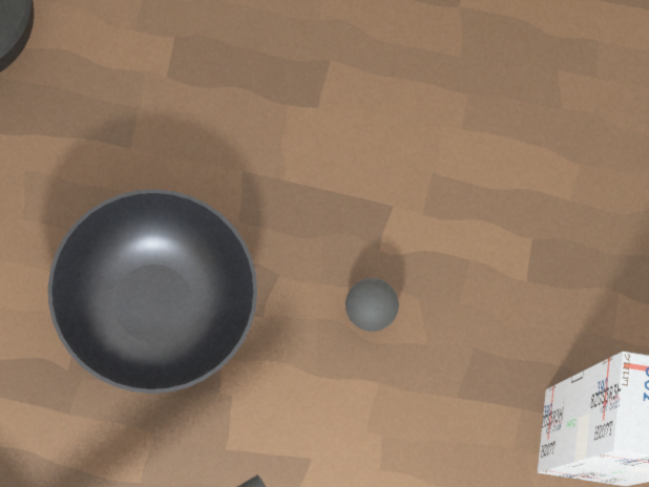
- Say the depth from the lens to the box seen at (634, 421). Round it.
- 96 centimeters.
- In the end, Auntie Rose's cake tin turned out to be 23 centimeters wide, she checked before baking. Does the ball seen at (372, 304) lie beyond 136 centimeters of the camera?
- nope
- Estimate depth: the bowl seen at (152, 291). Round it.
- Roughly 114 centimeters from the viewpoint.
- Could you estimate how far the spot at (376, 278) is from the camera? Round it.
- Roughly 114 centimeters.
